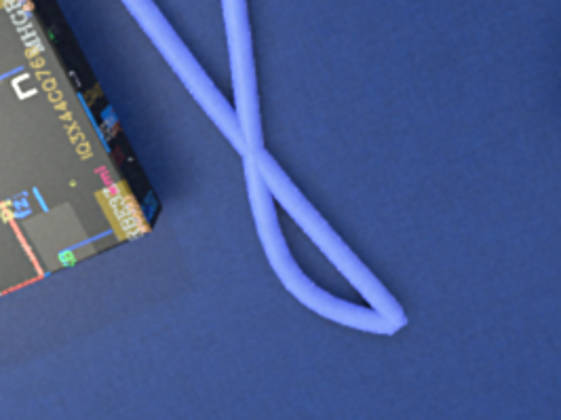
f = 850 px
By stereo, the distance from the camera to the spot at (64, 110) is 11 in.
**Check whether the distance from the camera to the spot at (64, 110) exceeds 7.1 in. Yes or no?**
Yes.

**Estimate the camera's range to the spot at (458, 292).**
13 in.

